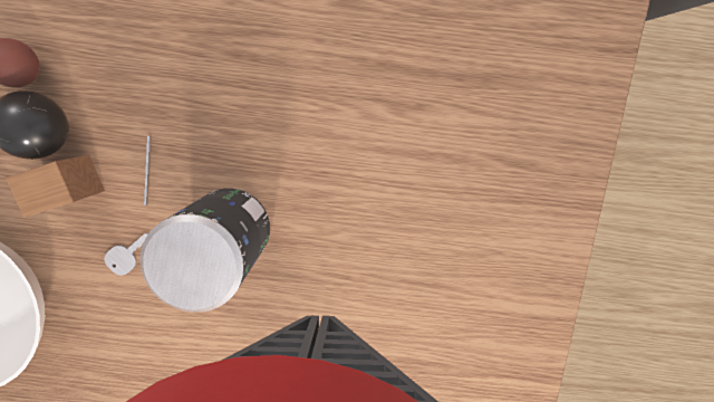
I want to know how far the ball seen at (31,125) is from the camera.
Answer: Roughly 0.364 meters
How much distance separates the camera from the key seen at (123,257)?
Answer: Roughly 0.437 meters
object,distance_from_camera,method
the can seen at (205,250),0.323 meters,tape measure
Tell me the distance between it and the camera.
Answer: 0.323 meters
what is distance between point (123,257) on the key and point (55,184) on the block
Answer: Roughly 0.094 meters
